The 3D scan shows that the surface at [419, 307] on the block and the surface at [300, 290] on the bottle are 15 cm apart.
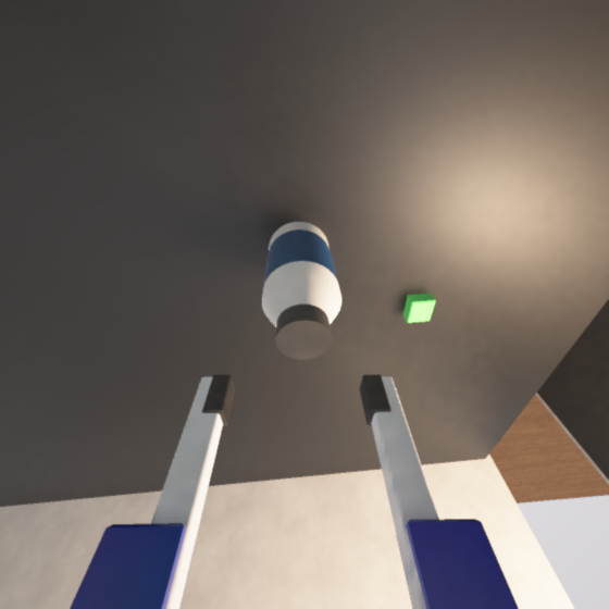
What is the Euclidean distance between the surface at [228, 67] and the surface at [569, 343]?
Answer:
43 cm
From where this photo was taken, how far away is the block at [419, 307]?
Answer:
24 cm
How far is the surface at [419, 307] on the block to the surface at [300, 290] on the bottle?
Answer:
15 cm
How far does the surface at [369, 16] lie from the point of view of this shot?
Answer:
13 cm
